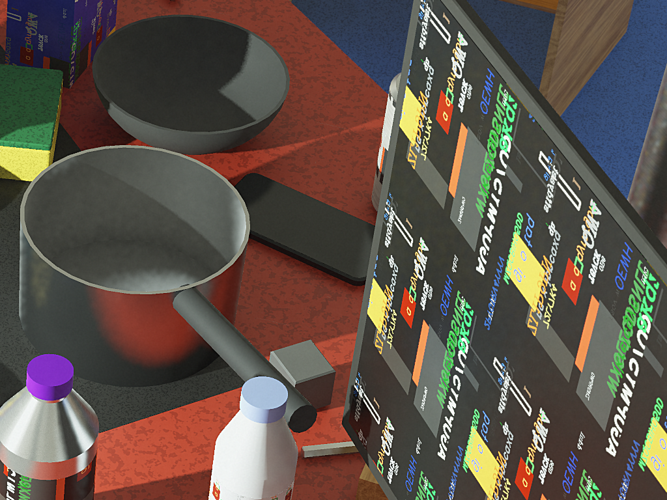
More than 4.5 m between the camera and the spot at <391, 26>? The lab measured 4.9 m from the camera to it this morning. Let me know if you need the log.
Yes.
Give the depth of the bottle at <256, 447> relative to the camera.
About 2 m.
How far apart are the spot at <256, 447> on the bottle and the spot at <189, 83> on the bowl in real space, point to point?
About 0.7 m.
